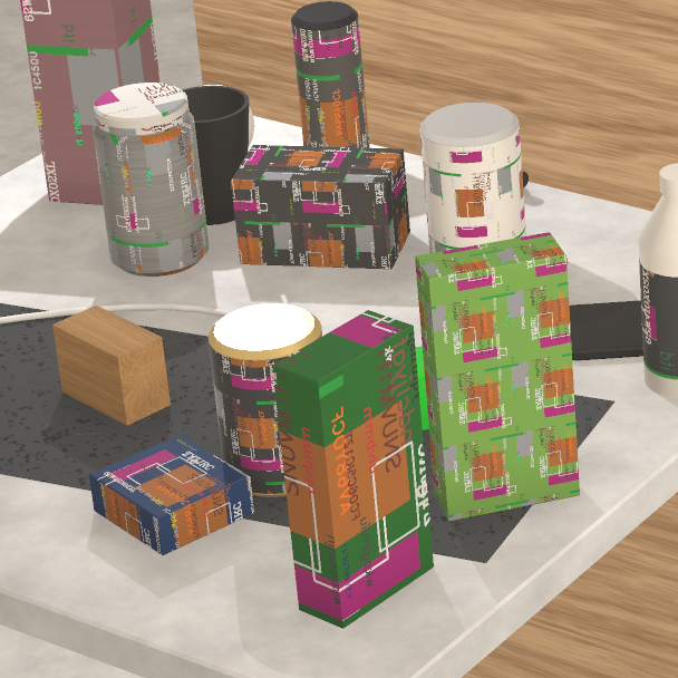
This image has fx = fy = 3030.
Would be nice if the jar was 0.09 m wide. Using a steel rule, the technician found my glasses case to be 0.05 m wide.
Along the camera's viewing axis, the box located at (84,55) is 2.35 m out.
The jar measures 0.07 m across.
